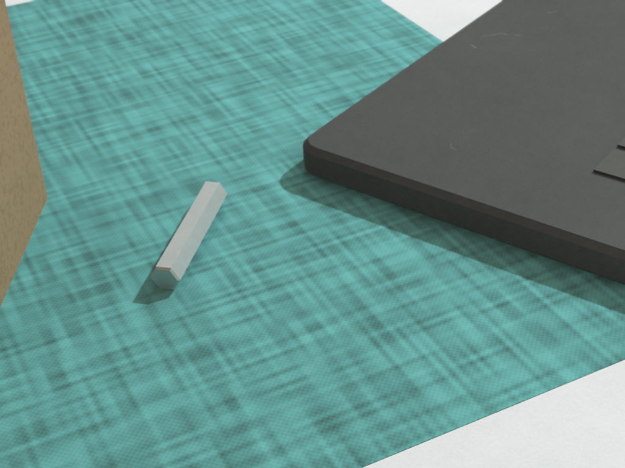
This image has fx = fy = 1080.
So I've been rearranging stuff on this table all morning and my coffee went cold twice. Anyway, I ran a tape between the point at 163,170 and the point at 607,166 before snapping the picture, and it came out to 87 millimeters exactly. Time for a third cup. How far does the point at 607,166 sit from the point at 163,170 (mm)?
87 millimeters
